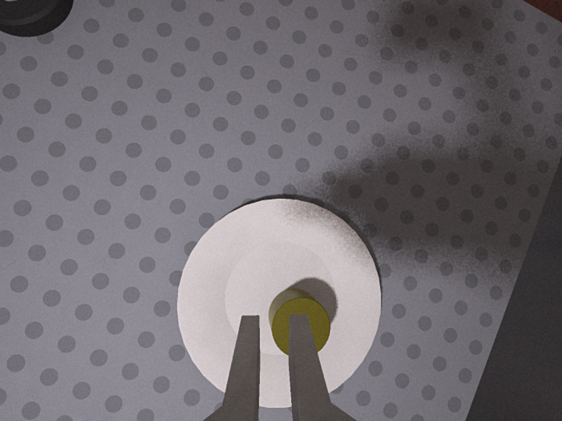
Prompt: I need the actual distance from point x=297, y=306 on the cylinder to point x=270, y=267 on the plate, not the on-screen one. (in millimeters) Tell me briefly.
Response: I get 55 millimetres.

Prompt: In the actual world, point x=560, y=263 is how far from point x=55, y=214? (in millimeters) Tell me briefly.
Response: Just about 1765 millimetres.

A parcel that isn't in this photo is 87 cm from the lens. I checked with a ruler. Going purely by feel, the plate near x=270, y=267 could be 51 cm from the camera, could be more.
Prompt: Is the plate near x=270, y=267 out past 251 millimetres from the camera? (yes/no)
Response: yes

